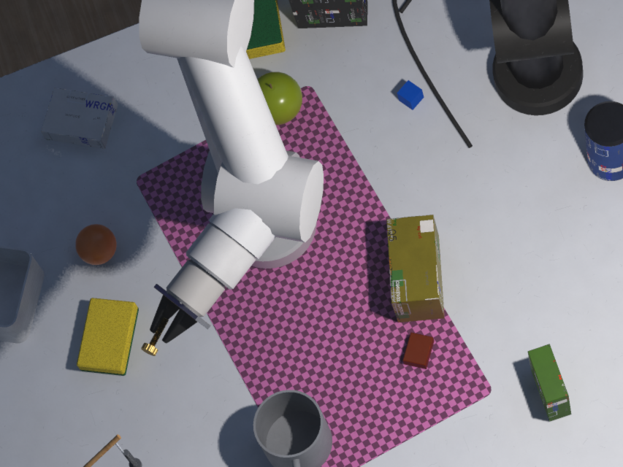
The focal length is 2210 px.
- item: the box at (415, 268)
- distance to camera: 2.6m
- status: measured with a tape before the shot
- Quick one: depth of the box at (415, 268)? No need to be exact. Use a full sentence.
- The box at (415, 268) has a depth from the camera of 2.6m.
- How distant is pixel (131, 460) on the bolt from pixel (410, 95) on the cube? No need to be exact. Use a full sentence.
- A straight line from pixel (410, 95) on the cube to pixel (131, 460) on the bolt would be 0.6m long.
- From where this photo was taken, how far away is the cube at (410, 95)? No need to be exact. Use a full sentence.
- Seen from the camera, the cube at (410, 95) lies at a depth of 2.7m.
